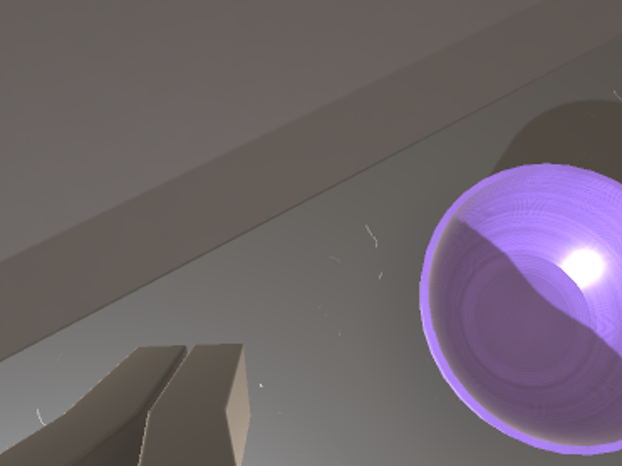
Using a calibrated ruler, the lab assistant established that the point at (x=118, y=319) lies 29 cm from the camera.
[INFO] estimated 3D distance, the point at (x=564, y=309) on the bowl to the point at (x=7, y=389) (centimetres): 28.8
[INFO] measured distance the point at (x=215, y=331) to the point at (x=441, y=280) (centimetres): 12.1
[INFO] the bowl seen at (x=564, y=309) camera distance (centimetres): 27.7
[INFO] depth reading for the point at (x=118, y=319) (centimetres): 29
